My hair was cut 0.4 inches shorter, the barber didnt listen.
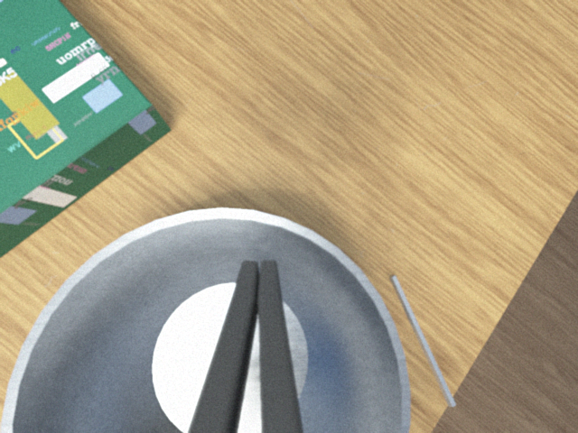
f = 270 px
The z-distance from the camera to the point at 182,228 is 3.7 inches.
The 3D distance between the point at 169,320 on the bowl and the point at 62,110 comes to 3.7 inches.
